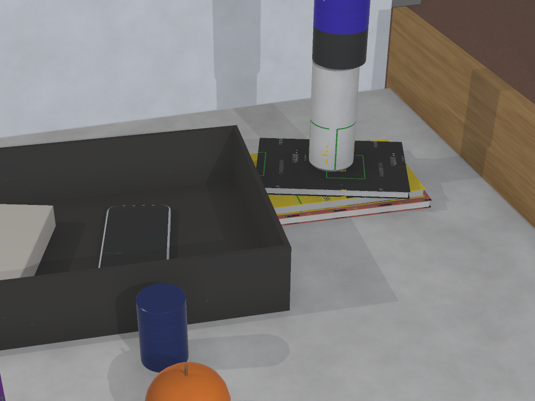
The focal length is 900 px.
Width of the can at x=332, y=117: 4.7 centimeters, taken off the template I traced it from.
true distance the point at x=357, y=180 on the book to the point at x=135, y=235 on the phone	23.7 centimeters
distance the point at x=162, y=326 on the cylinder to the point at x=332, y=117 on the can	31.8 centimeters
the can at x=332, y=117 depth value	91.6 centimeters
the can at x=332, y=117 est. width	4.7 centimeters
